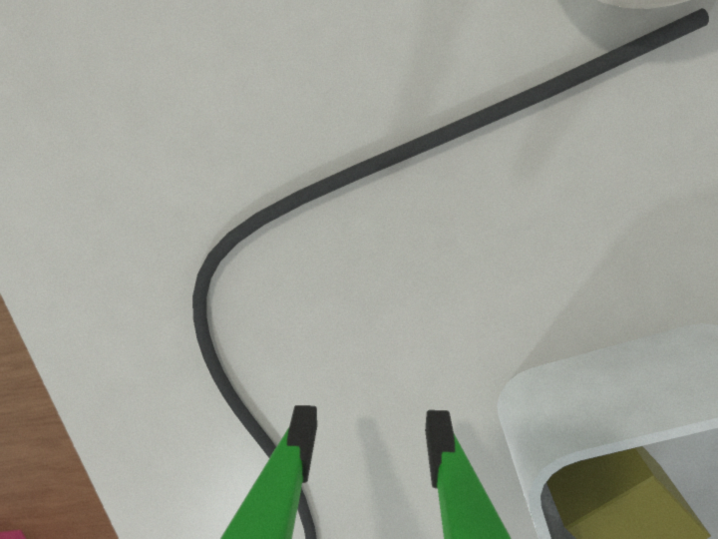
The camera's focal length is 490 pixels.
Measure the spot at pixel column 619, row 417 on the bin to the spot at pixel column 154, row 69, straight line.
~22 cm.
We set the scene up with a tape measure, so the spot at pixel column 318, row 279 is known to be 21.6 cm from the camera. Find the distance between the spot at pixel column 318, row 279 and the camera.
21.6 cm.
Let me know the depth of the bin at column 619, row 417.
~18.1 cm.
